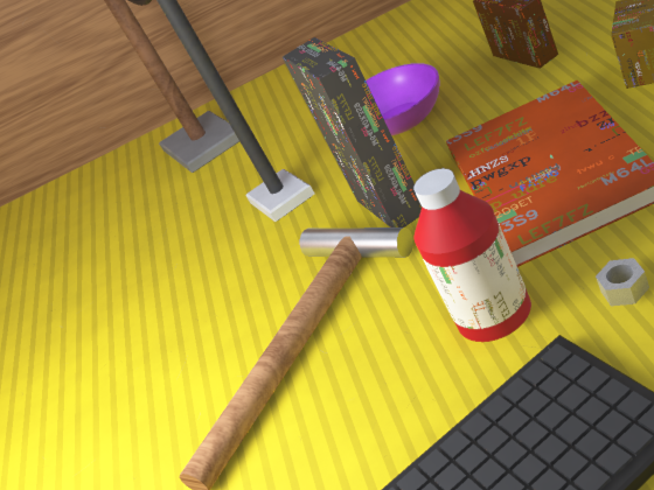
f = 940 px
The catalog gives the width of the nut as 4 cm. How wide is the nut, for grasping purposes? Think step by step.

Physical span = 4.0 cm, as given
No estimate is needed, so the answer is 4.0 cm.
